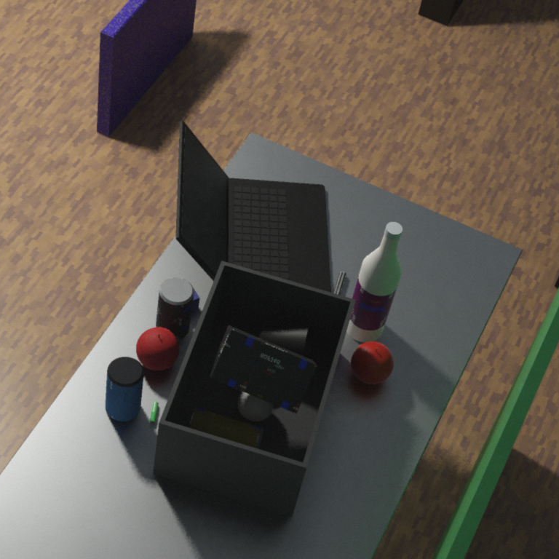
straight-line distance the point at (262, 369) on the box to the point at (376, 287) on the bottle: 0.29 m
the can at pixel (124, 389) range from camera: 2.34 m
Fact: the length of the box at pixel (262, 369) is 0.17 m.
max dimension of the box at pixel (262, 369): 0.17 m
